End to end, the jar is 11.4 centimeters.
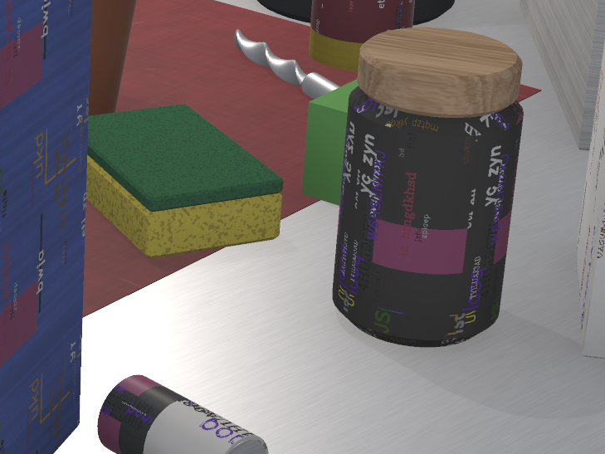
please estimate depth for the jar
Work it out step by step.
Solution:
True size ≈ 11.4 cm (as stated)
Edge pixels: (412, 346), (443, 28)
Apparent size = √((443 - 412)² + (346 - 28)²) = 320 px
Focal length ≈ 1930 px
Depth = focal length × true size / apparent size = 1930 × 11.4 / 320 = 68.8 cm
